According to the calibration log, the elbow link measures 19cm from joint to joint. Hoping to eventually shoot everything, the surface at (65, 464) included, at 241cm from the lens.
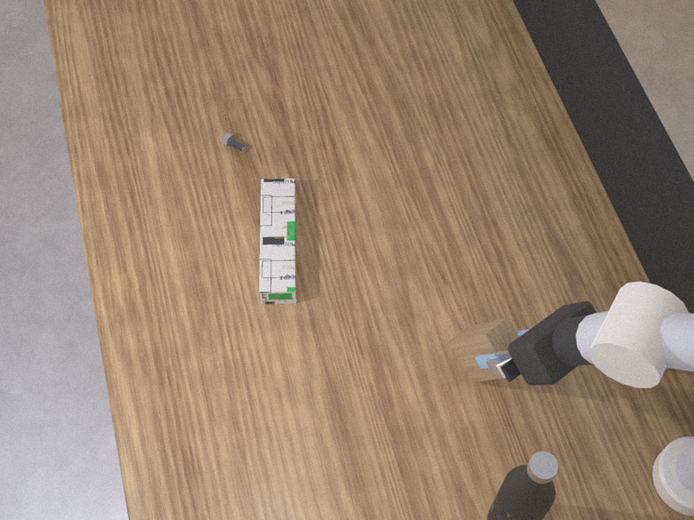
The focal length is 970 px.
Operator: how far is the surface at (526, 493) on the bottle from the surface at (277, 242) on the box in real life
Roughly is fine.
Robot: About 52cm.
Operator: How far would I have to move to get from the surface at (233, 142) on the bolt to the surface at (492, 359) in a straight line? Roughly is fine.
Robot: It's about 56cm.
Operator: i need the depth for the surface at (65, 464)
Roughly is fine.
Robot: The camera is 188cm from the surface at (65, 464).
